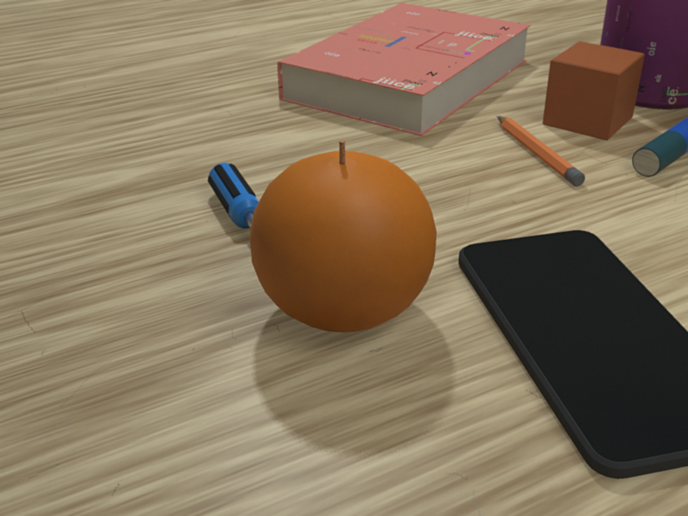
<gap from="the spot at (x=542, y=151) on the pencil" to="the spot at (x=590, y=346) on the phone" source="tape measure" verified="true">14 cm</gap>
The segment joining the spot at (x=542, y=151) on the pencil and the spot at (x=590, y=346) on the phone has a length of 14 cm.
